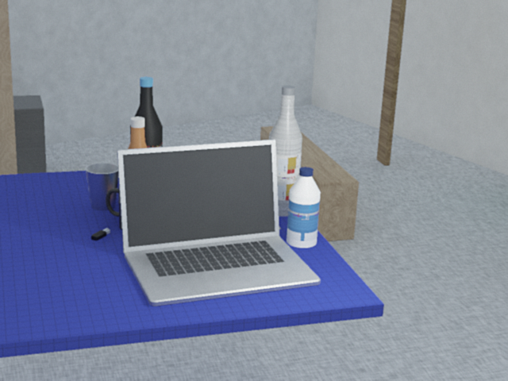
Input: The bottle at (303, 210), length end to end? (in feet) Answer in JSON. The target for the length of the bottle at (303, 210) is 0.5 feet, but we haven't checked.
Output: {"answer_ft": 0.6}
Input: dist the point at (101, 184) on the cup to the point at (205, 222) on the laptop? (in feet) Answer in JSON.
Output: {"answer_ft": 1}
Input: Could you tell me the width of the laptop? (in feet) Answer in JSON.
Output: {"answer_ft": 1.1}
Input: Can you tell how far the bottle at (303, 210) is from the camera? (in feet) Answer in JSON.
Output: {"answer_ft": 6.1}
